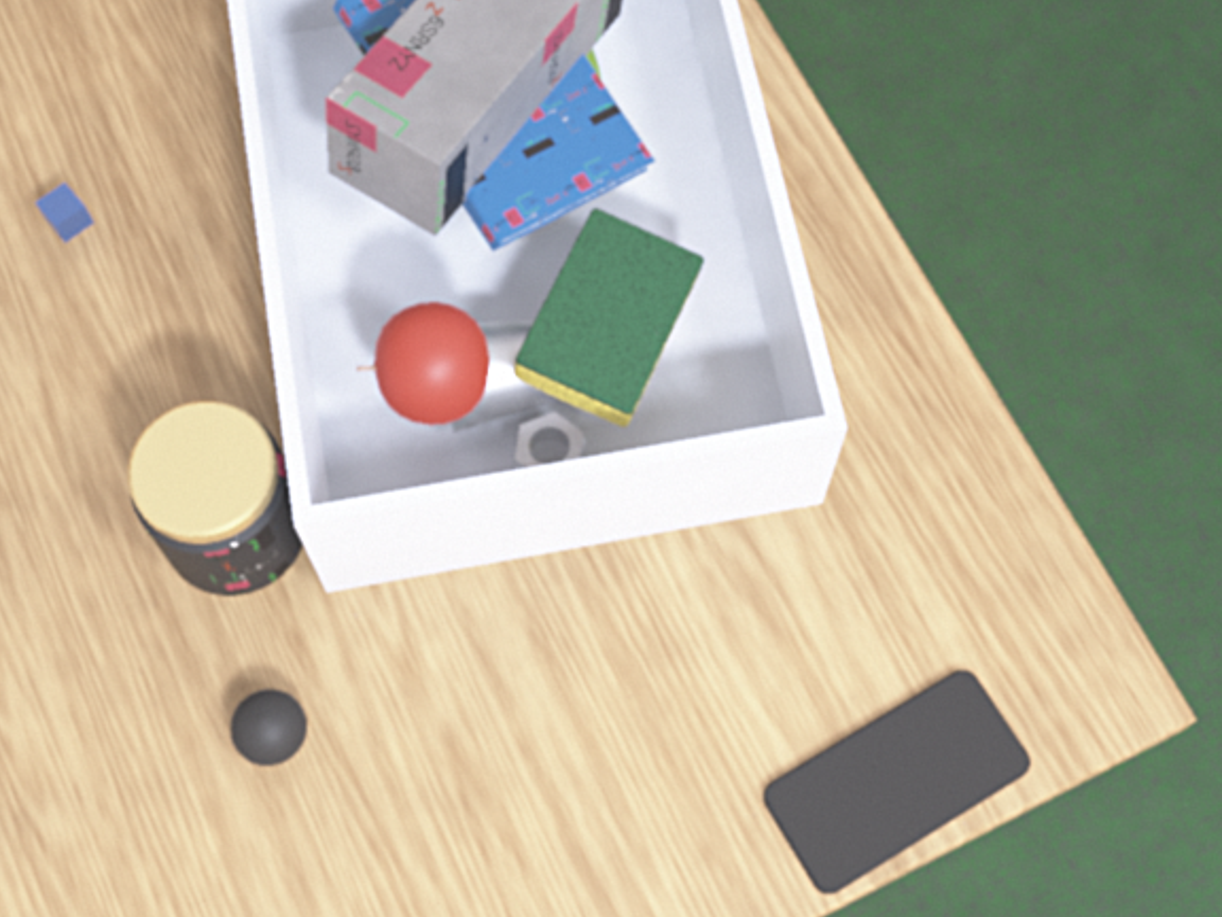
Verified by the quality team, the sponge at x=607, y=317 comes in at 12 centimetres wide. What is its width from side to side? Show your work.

Actual size ≈ 12.0 cm, as given
Answer: 12.0 cm
